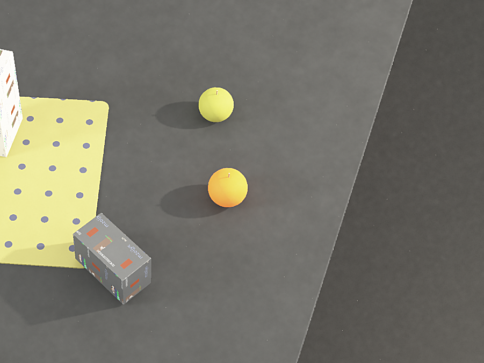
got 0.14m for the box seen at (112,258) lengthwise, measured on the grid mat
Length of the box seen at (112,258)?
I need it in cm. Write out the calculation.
Actual span ≈ 14.0 cm (your figure)
So the length is 14.0 cm.
